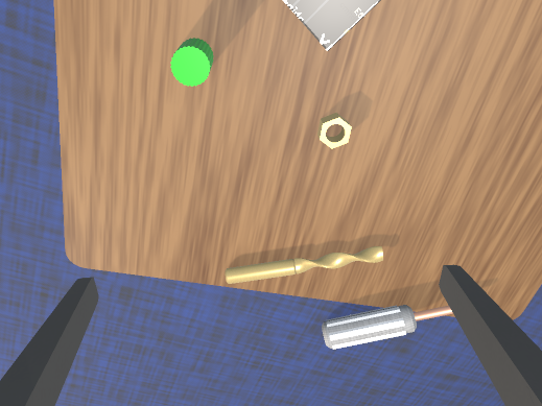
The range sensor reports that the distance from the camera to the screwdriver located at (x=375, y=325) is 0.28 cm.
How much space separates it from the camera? It looks closer to 35.8 cm, so I'd double-check that 0.28 cm.
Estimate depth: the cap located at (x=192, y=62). 23.7 cm
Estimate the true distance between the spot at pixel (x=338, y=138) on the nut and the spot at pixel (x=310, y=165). 2.9 cm
